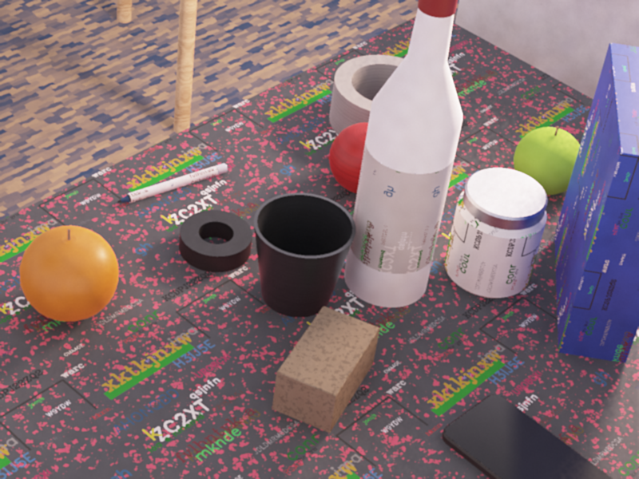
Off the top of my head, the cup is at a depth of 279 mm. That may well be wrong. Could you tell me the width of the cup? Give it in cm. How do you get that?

Distance from the camera ≈ 115.5 cm
Edges: (255, 237), (341, 270)
Span in the image = √((341 - 255)² + (270 - 237)²) = 92 px
Focal length ≈ 1360 px
Actual span = distance from the camera × span in the image / focal length = 115.5 × 92 / 1360 = 7.8 cm
